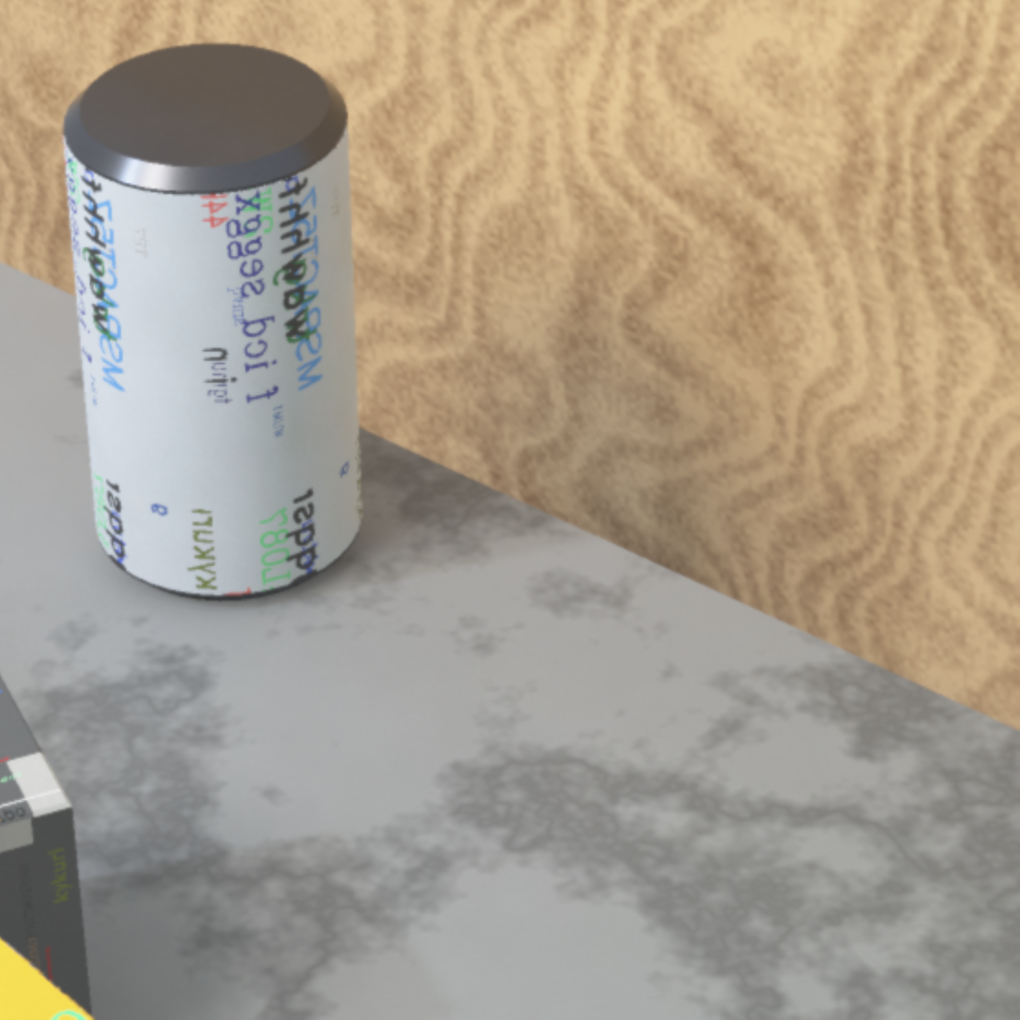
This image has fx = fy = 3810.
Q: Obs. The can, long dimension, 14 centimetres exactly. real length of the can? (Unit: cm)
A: 14
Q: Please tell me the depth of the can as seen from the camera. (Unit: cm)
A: 91.9
